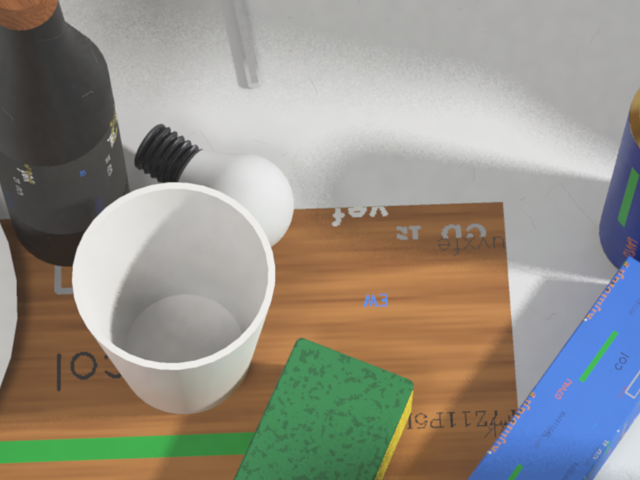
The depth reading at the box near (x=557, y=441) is 110.3 cm.
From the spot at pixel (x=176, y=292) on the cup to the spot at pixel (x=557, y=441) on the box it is 20.1 cm.
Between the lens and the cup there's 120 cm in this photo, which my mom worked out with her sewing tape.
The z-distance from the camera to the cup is 120 cm.
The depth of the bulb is 117.8 cm.
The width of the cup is 9.2 cm.
